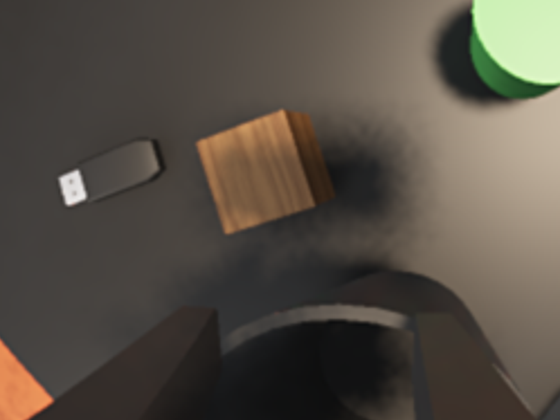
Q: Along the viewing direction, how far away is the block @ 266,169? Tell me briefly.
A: About 0.191 m.
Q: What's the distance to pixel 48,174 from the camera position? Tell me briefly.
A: Close to 0.256 m.
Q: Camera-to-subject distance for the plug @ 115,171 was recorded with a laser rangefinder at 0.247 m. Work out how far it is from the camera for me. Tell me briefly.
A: 0.247 m.
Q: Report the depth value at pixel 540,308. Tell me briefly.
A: The camera is 0.211 m from pixel 540,308.
